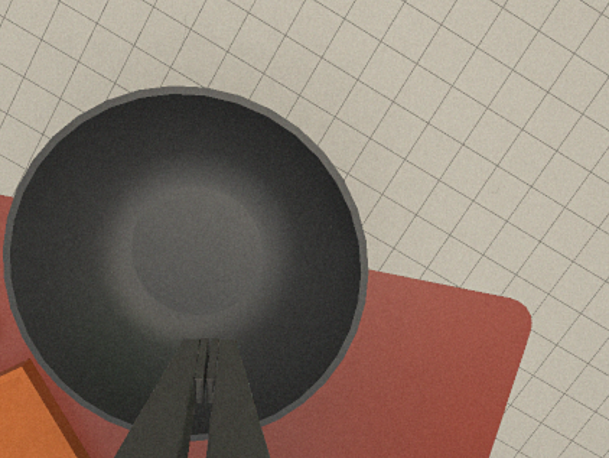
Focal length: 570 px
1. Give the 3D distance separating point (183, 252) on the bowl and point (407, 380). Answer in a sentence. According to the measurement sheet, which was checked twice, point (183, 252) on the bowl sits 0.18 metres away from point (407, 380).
No need to estimate: it's 0.18 metres.
